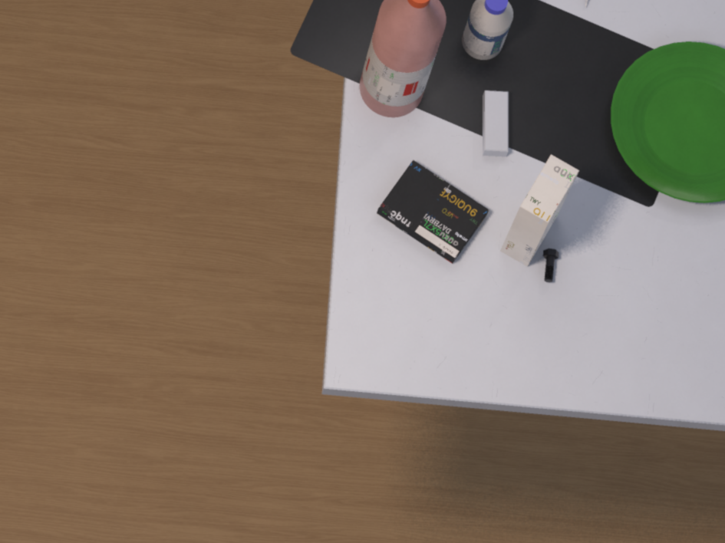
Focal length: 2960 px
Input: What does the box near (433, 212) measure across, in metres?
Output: 0.12
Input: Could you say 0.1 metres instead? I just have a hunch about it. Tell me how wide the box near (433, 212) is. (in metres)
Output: 0.12
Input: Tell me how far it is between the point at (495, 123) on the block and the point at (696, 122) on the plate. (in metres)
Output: 0.28
